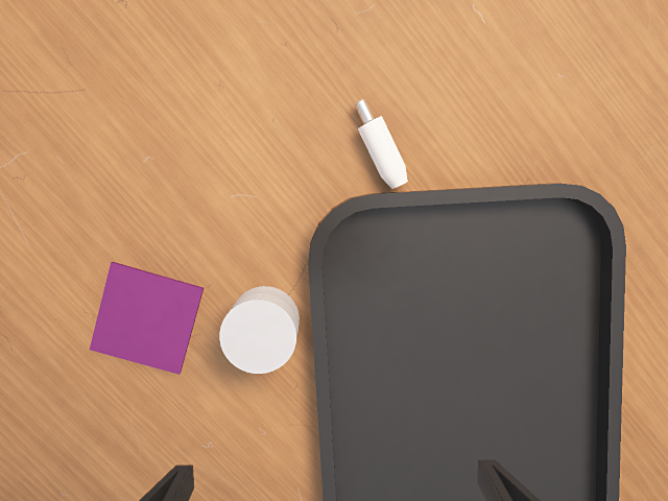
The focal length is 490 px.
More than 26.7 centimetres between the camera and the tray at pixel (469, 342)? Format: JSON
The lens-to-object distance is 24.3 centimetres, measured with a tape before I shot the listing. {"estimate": false}
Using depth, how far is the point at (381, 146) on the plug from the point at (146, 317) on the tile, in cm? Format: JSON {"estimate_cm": 13.9}
